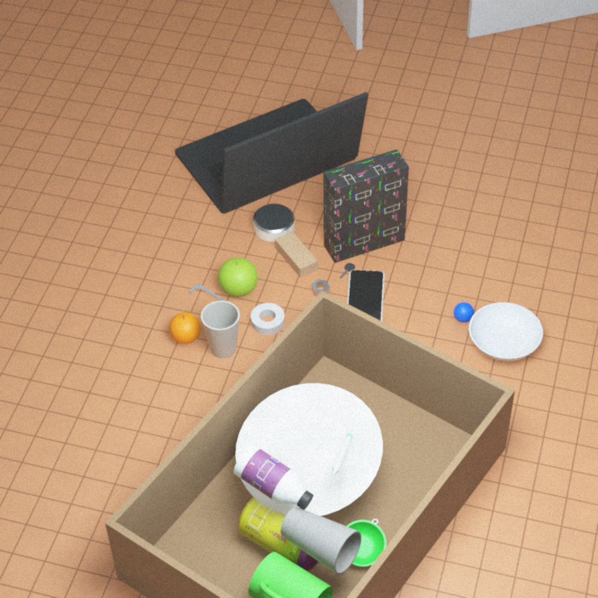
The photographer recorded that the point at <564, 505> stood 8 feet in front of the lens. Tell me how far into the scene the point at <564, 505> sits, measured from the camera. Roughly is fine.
8 feet

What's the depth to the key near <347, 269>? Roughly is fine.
9 feet

